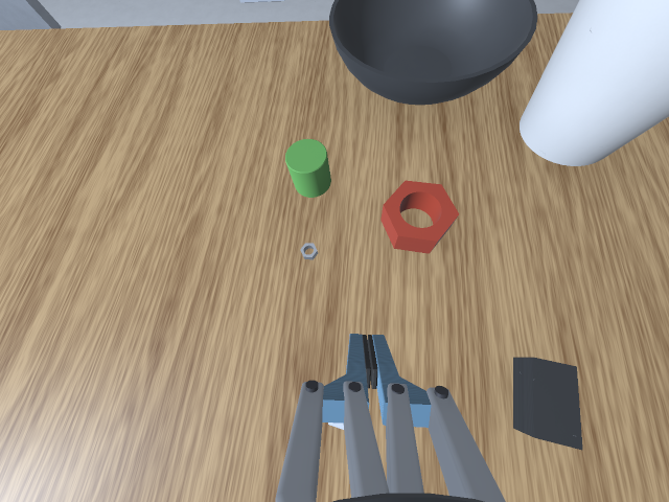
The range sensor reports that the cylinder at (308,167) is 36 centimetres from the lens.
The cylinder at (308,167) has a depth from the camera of 36 centimetres.
